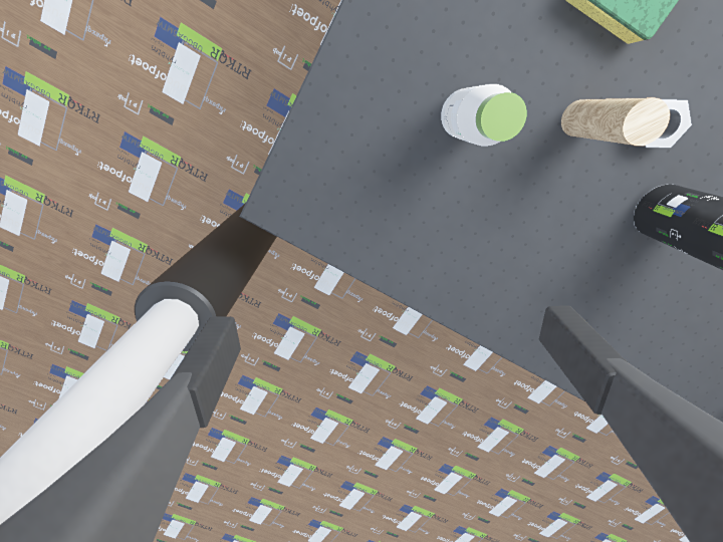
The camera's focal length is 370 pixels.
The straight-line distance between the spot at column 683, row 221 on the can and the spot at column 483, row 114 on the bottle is 8.5 inches.
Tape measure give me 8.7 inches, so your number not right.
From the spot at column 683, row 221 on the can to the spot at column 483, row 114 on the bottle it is 8.7 inches.
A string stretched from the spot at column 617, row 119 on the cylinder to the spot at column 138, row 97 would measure 47.6 inches.
